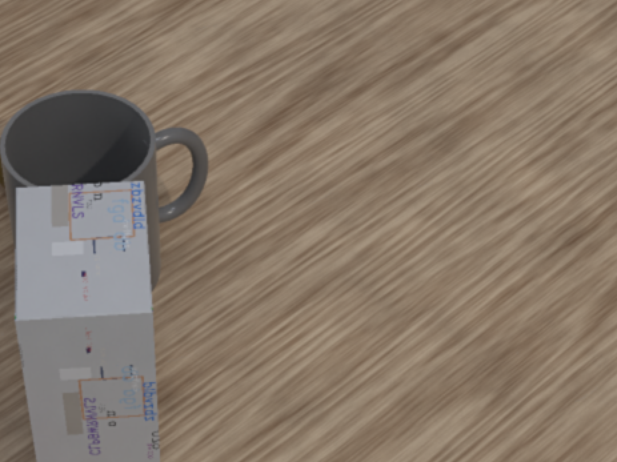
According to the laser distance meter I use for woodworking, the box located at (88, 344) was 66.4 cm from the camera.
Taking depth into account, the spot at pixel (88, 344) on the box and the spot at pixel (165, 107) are 32.6 cm apart.
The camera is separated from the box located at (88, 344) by 66.4 cm.
